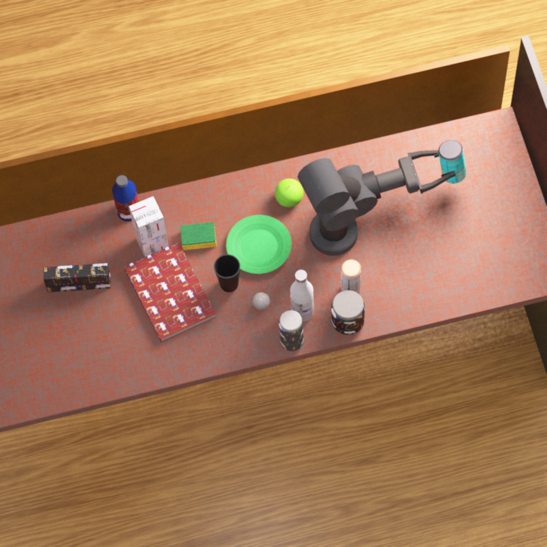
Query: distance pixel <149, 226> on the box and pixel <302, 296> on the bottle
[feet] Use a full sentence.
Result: As the crow flies, pixel <149, 226> on the box to pixel <302, 296> on the bottle is 1.5ft.
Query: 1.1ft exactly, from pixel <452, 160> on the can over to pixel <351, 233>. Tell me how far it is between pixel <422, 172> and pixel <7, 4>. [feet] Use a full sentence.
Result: The segment joining pixel <422, 172> and pixel <7, 4> has a length of 5.8ft.
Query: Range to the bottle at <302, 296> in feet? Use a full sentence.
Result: The bottle at <302, 296> has a depth from the camera of 16.1ft.
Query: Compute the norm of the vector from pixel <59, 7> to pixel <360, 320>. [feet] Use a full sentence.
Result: Taking depth into account, pixel <59, 7> and pixel <360, 320> are 6.2ft apart.
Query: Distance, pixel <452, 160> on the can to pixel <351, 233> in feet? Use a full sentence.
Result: The direct distance between pixel <452, 160> on the can and pixel <351, 233> works out to 1.1ft.
